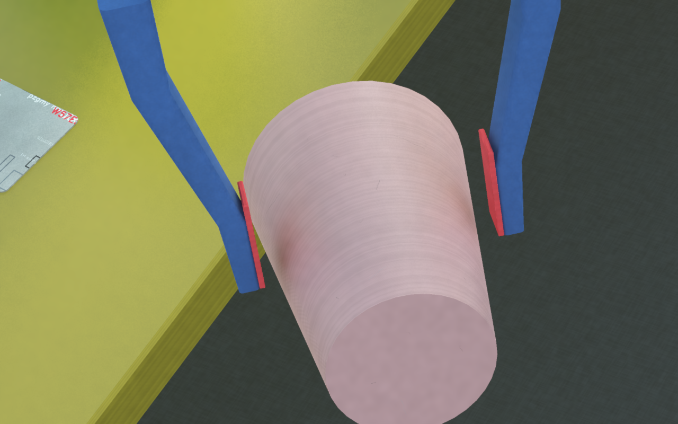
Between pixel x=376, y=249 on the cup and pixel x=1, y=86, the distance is 49 cm.
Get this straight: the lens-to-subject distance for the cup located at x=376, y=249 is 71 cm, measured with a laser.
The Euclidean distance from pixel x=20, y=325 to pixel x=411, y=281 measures 40.3 cm.
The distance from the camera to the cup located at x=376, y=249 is 71 cm.
